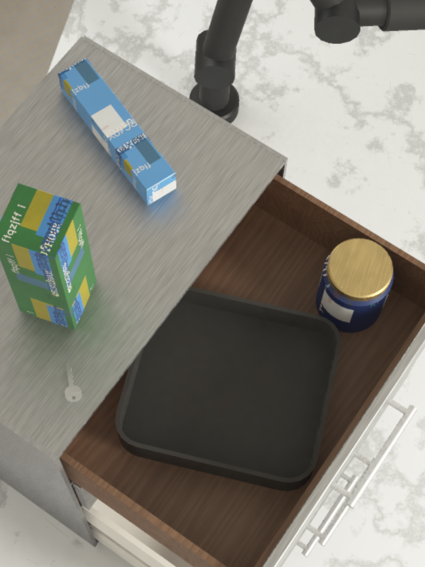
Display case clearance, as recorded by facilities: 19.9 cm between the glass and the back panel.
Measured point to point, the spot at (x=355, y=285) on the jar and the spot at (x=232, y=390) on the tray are 20.9 cm apart.
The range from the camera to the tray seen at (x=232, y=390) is 141.2 cm.
